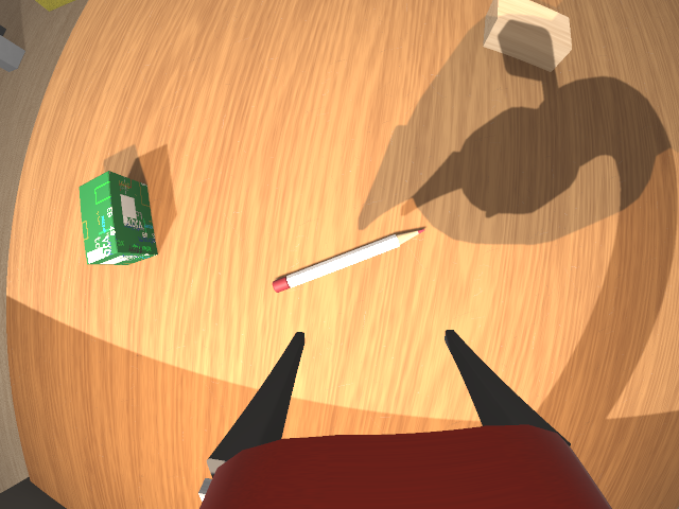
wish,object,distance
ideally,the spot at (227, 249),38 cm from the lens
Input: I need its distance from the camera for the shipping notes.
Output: Its depth is about 28.4 cm.
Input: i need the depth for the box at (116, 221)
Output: Looks like 23.3 cm.
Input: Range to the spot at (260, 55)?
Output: The depth is 28.8 cm.
